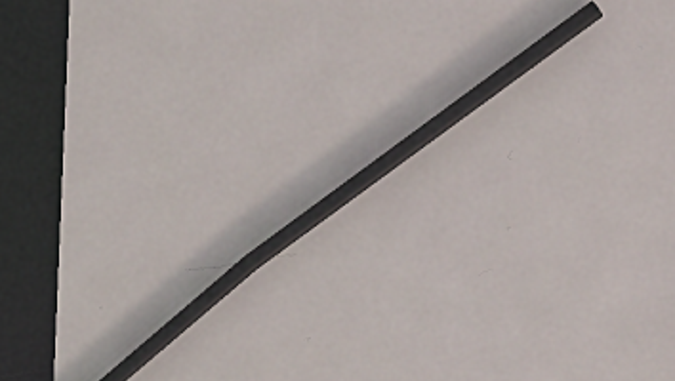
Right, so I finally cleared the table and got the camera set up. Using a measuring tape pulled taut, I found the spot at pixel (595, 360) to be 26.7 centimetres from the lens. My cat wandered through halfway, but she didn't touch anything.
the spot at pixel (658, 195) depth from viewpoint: 25.8 centimetres
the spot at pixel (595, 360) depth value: 26.7 centimetres
